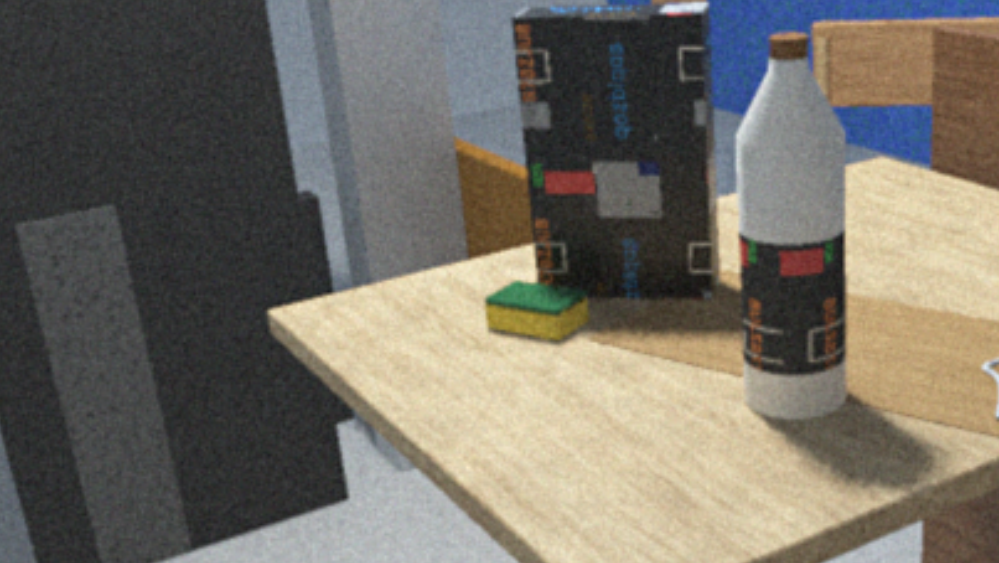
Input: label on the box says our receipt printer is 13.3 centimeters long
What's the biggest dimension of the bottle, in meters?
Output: 0.315
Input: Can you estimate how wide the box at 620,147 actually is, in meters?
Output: 0.189
